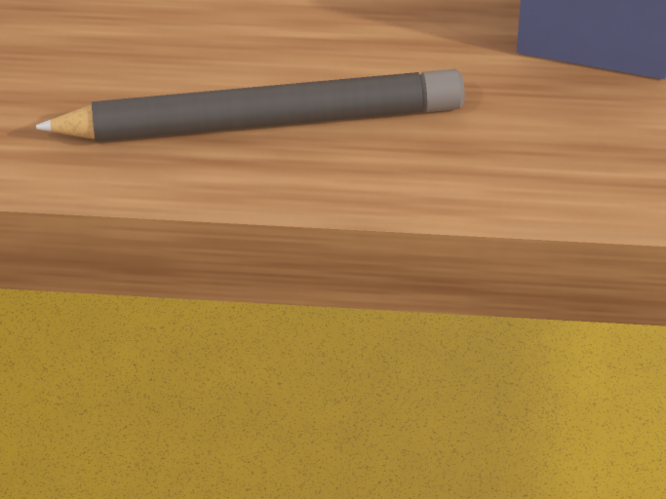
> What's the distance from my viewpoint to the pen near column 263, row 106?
43.8 cm
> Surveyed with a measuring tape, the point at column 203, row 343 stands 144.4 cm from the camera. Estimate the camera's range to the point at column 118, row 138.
43.3 cm
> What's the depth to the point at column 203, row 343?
144.4 cm
